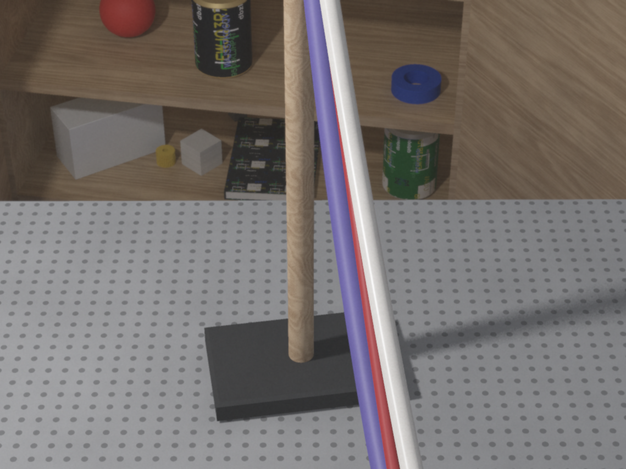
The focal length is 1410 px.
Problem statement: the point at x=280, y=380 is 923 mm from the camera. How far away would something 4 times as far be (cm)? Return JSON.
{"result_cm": 369.2}
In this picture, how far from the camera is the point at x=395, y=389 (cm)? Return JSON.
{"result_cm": 58.4}
